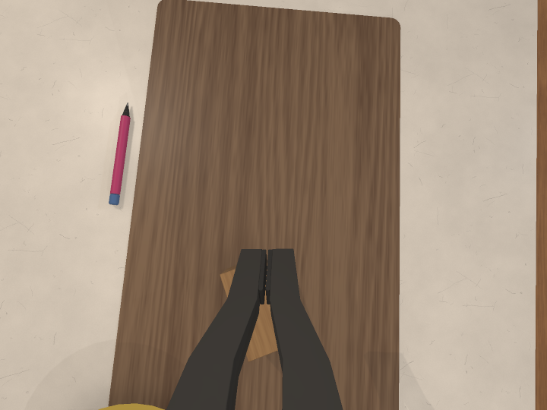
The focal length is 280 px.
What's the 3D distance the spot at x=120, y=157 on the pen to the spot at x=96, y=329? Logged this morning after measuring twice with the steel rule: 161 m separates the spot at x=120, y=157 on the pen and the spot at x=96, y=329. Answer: Roughly 161 mm. The 161 m figure must have the wrong number or unit.
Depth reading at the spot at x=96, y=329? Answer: 260 mm
